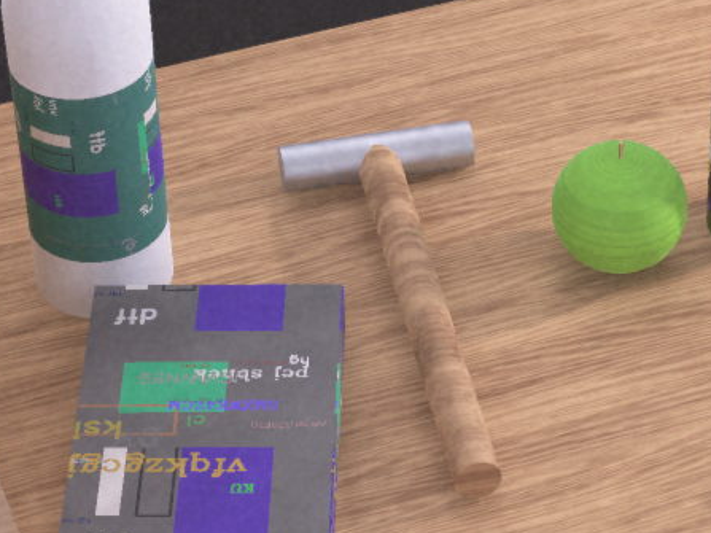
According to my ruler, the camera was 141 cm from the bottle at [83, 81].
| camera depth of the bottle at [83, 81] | 141 cm |
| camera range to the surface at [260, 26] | 187 cm |
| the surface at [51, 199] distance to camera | 146 cm |
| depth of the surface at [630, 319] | 149 cm |
